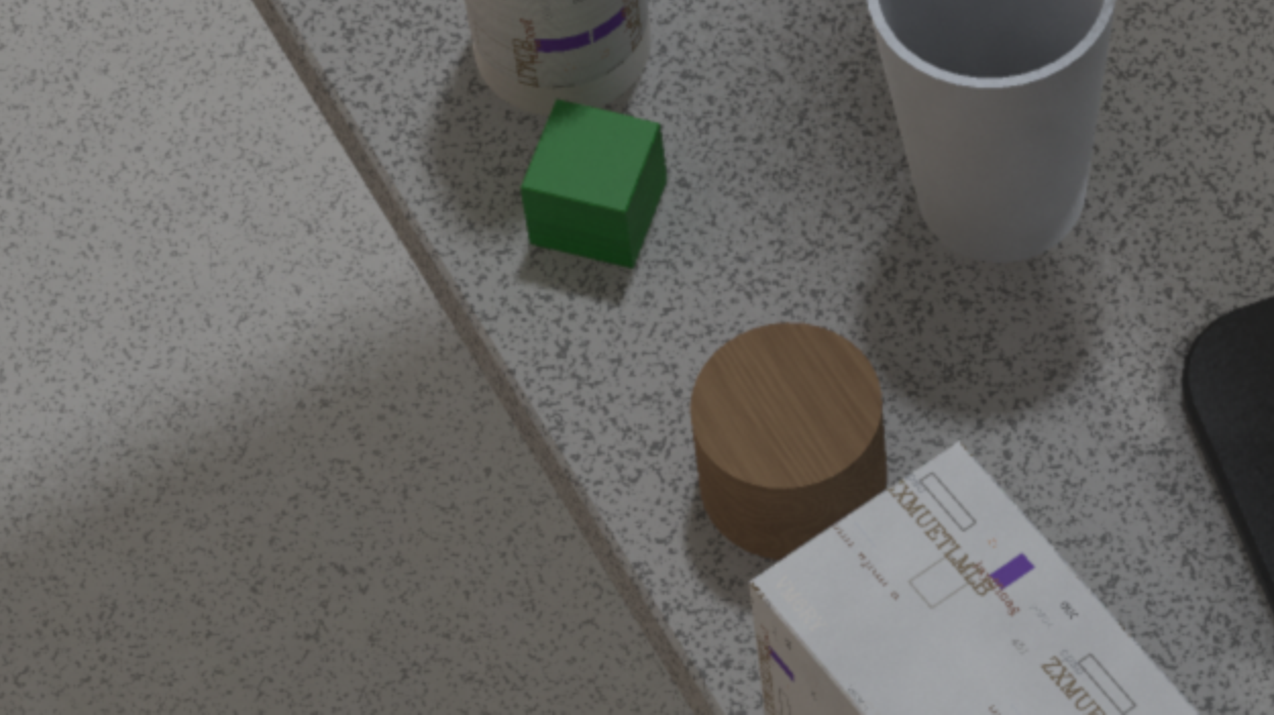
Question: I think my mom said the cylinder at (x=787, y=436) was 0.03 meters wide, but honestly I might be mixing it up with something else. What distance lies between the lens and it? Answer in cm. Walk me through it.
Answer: Real size ≈ 5.2 cm
Endpoints: (697, 451), (883, 427)
Size in pixels = sqrt((883 - 697)^2 + (451 - 427)^2) = 188 px
Focal length ≈ 6500 px
Distance = focal length * real size / size in pixels = 6500 * 5.2 / 188 = 179.8 cm
